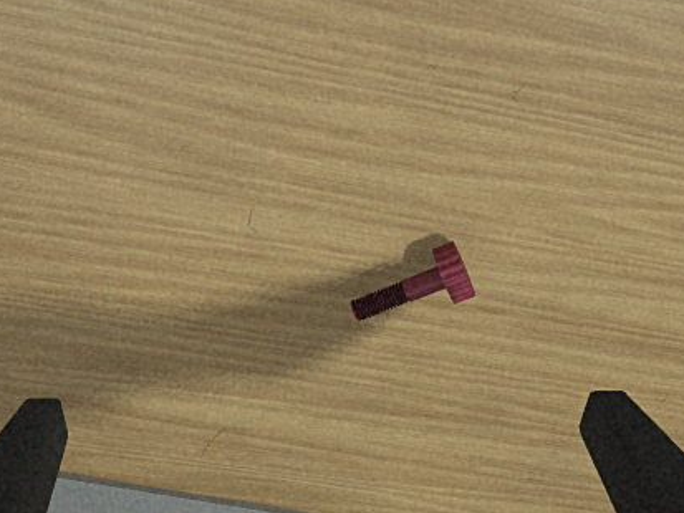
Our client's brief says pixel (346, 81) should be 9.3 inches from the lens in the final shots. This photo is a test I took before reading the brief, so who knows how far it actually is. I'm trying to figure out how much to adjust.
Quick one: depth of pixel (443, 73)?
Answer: 6.7 inches, roughly.
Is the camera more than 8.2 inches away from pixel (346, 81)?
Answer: No
